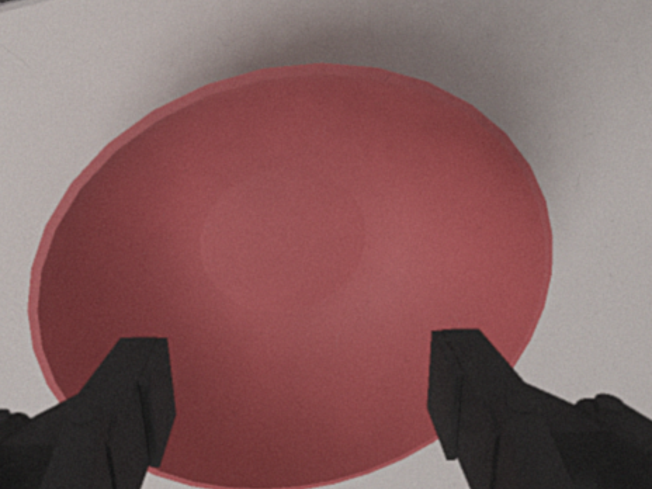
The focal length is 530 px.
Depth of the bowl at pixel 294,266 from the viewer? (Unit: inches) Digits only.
9.6
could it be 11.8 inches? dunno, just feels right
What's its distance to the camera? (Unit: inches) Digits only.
9.6
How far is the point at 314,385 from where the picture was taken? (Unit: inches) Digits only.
10.2
